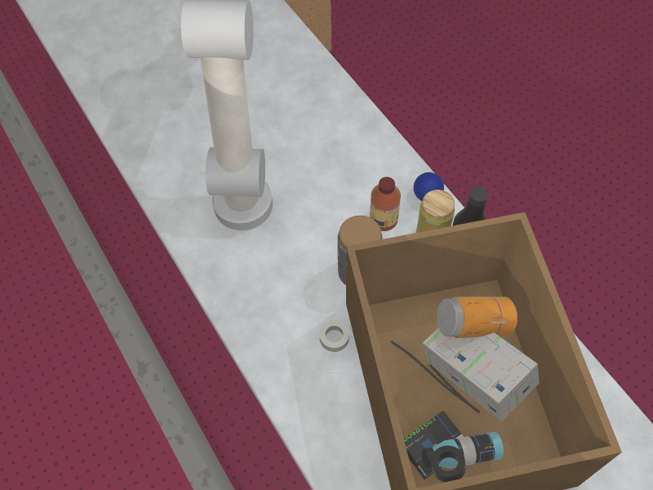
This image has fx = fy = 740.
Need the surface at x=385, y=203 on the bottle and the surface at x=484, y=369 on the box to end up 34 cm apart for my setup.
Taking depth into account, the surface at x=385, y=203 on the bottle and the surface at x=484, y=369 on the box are 38 cm apart.
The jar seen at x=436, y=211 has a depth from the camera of 134 cm.
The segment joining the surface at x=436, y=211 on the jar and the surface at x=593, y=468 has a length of 50 cm.
